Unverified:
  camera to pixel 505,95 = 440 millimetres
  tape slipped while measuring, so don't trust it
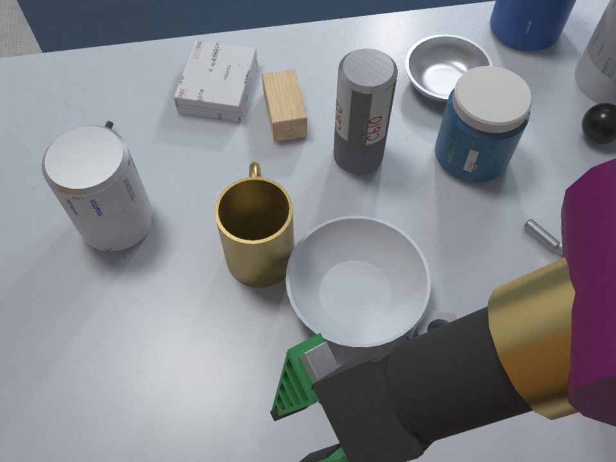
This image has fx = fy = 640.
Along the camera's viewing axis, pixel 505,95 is 600 millimetres out.
